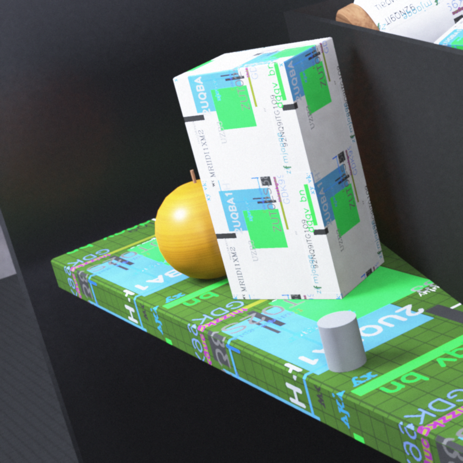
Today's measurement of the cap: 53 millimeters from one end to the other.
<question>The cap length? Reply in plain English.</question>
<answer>The stated value is 53 millimeters.</answer>
